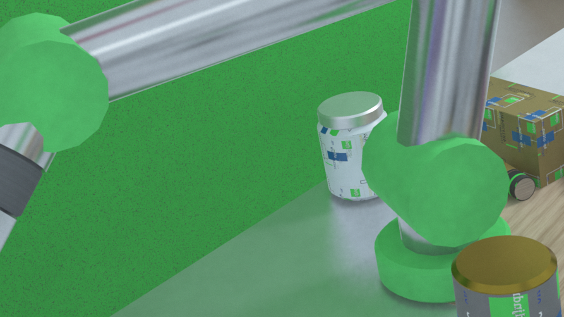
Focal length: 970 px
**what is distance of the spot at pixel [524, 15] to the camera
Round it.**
around 154 inches

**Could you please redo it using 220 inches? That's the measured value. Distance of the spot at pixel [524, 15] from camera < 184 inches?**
no

